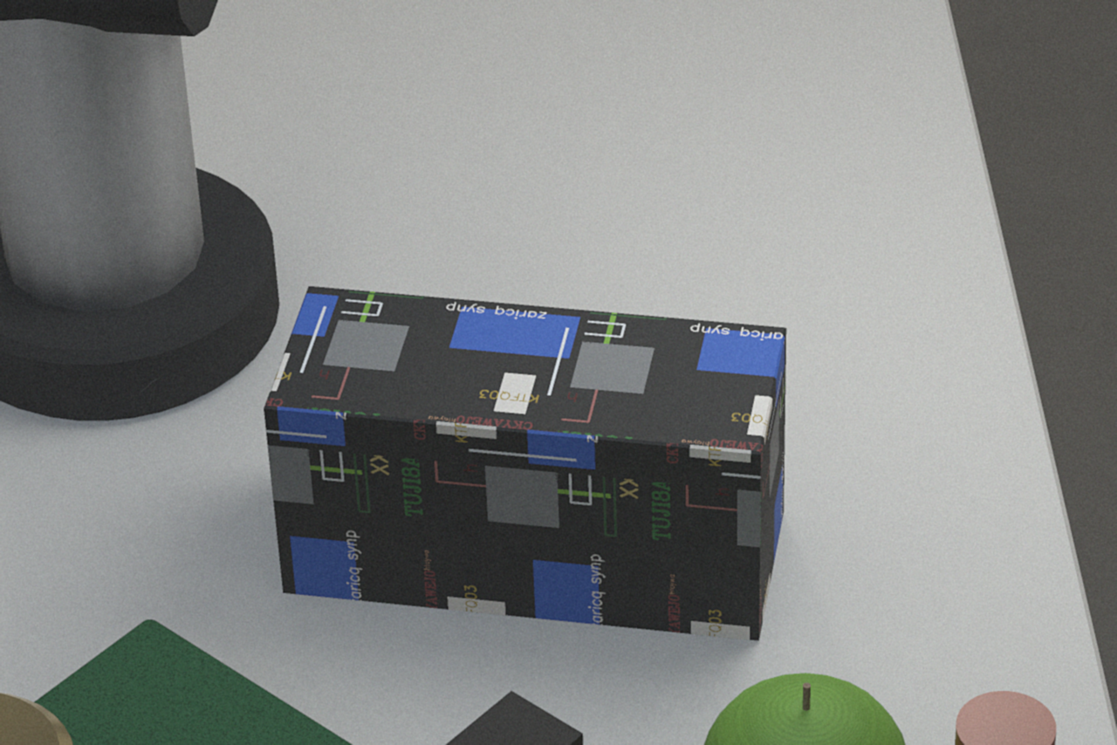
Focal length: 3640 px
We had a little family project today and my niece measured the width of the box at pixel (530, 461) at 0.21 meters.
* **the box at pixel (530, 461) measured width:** 0.21 meters
